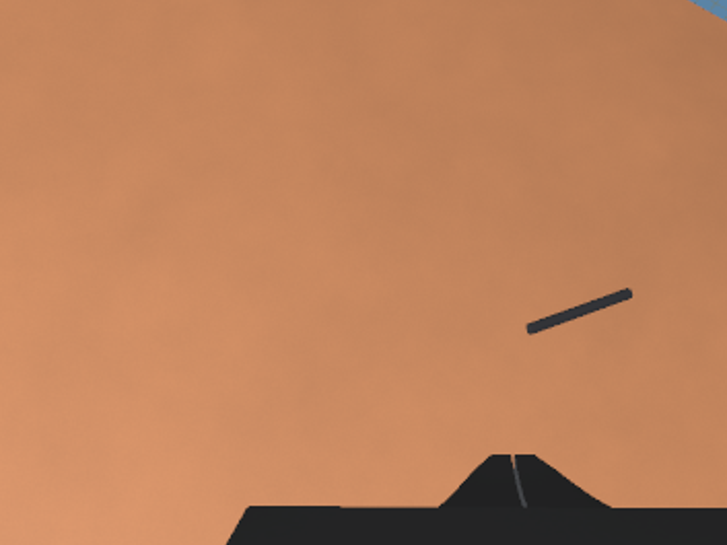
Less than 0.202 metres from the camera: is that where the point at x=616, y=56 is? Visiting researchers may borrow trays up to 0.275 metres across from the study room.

No

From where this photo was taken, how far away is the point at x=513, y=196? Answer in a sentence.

It's roughly 0.296 metres from the lens.

